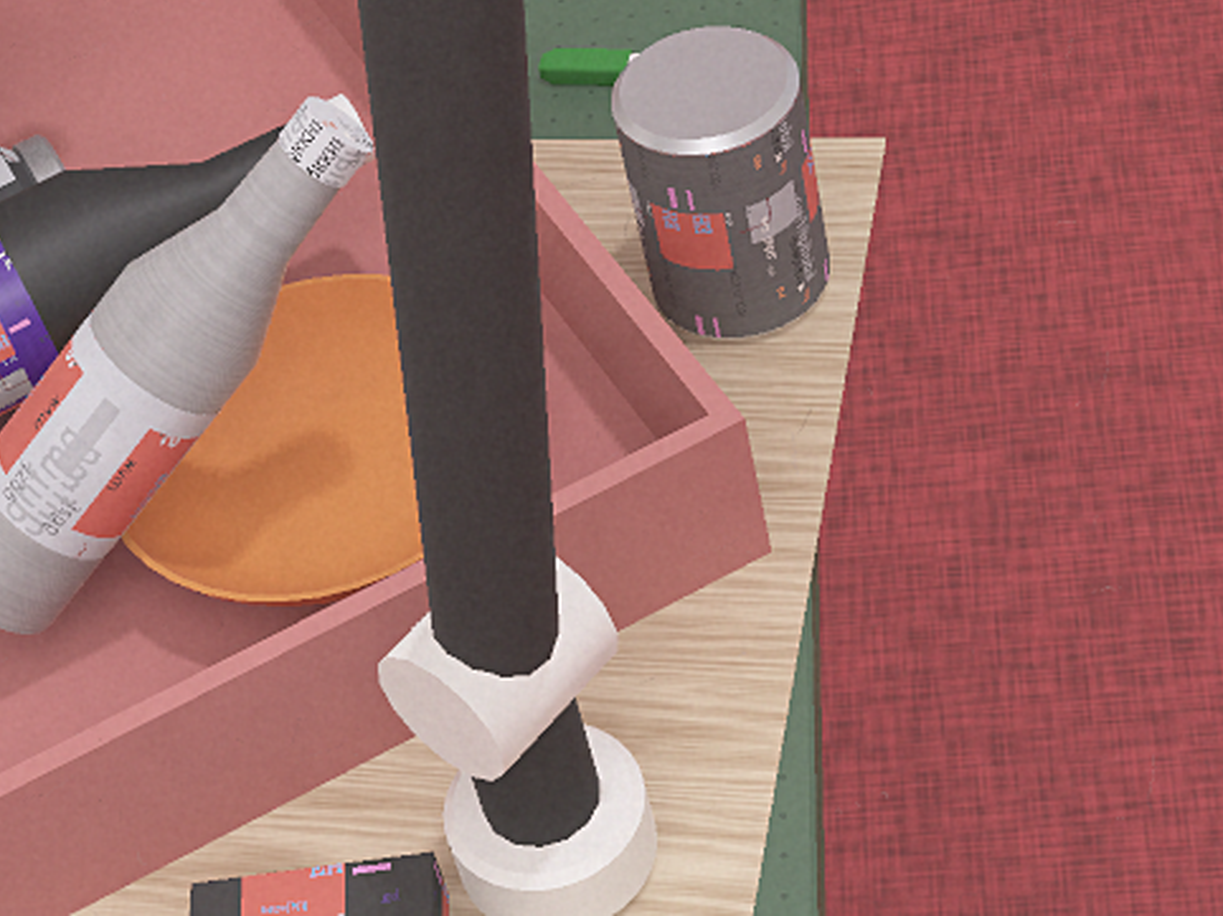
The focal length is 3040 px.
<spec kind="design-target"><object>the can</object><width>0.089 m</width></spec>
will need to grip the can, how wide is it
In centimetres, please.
7.1 cm
